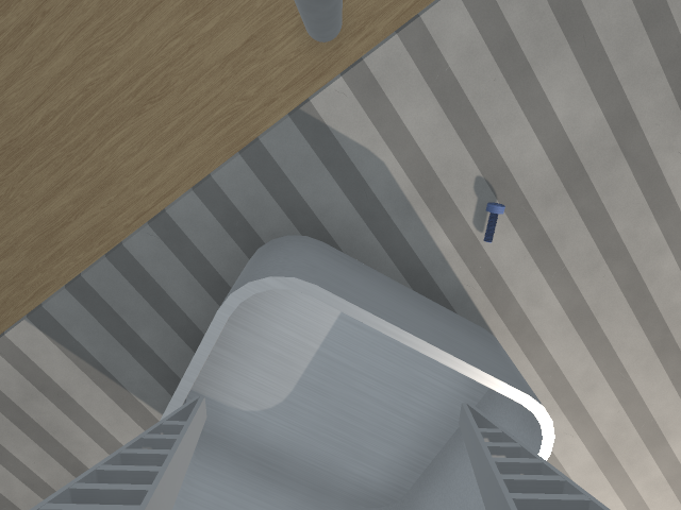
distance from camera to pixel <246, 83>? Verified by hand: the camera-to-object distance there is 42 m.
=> It looks closer to 42.1in, so I'd double-check that 42 m.
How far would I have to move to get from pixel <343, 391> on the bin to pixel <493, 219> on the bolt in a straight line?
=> Estimated: 6.7in.
